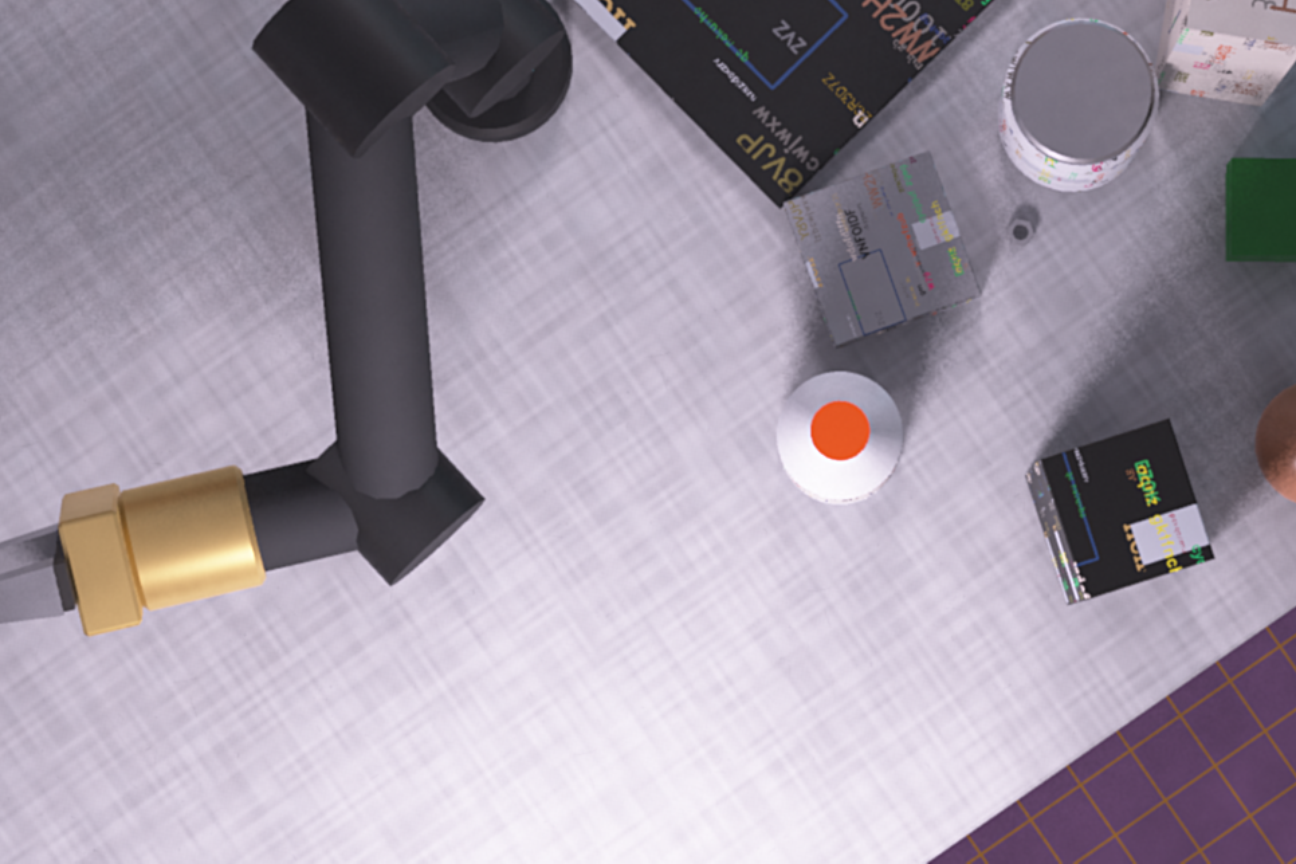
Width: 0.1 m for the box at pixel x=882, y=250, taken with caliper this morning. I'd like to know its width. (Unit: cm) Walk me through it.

Actual size = 10.0 cm (from the question)
Answer: 10.0 cm
